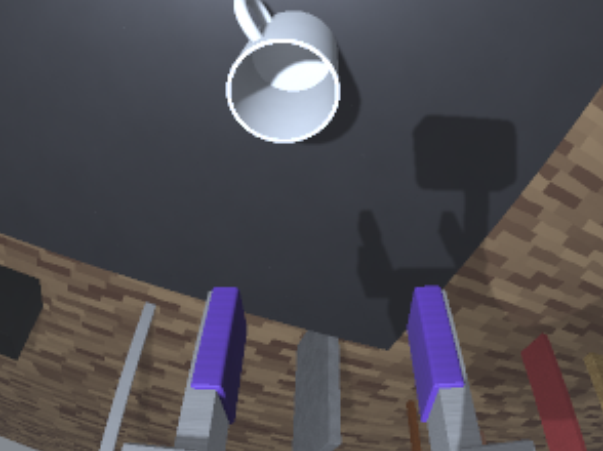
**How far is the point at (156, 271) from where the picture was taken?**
The camera is 0.578 m from the point at (156, 271).

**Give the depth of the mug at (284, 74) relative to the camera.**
The mug at (284, 74) sits about 0.401 m away.

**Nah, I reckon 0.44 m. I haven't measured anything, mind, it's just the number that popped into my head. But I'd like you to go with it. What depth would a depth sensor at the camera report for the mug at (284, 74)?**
It's 0.401 m away.

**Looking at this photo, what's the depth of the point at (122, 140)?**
Close to 0.454 m.

